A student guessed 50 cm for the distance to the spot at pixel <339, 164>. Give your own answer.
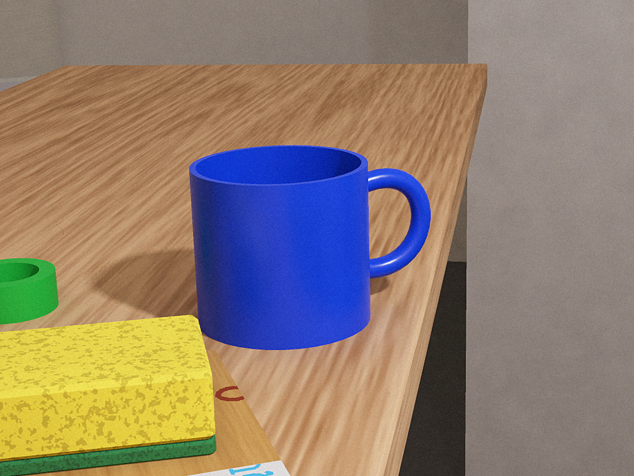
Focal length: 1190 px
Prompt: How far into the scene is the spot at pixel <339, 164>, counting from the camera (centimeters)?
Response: 58.4 cm

